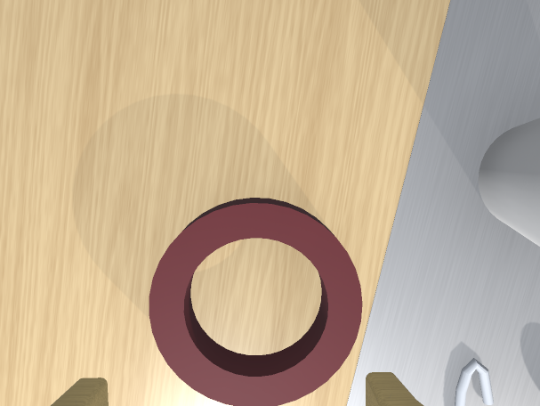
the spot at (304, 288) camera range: 251 millimeters
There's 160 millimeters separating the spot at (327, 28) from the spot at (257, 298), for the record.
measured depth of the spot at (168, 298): 231 millimeters
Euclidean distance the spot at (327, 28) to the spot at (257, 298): 160 millimeters
